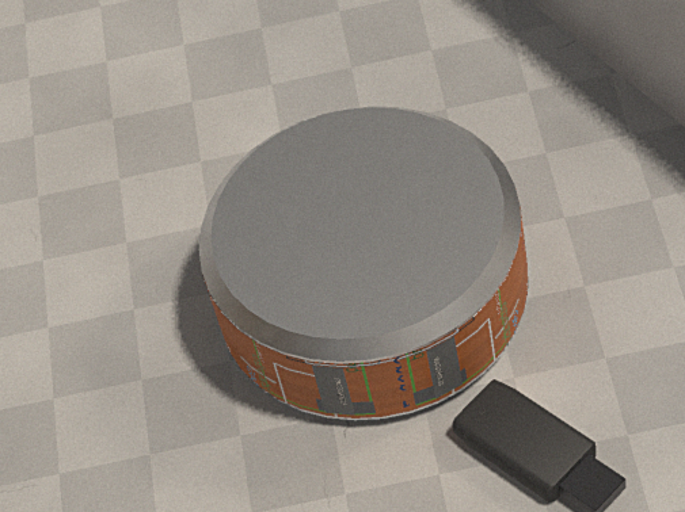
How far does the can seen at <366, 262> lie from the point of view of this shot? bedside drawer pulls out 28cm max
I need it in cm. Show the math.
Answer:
Real size ≈ 8.2 cm
Edges: (209, 294), (523, 231)
Apparent size = √((523 - 209)² + (294 - 231)²) = 320 px
Focal length ≈ 1960 px
Depth = focal length × real size / apparent size = 1960 × 8.2 / 320 = 50.2 cm
